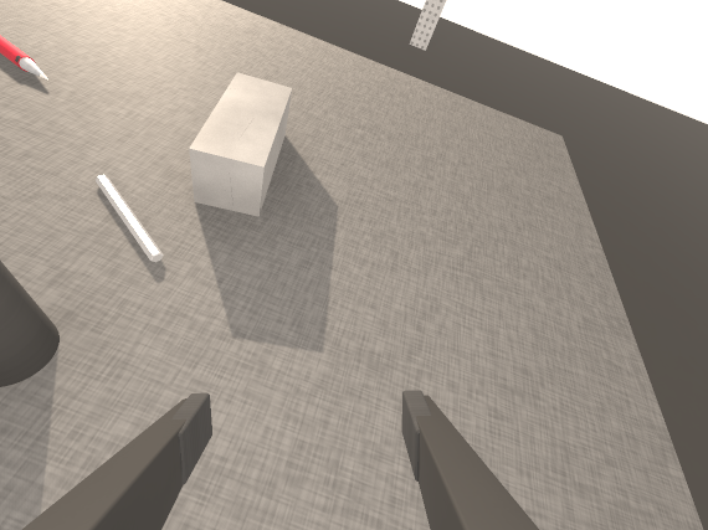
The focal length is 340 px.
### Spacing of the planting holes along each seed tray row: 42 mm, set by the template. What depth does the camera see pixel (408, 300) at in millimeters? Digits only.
211

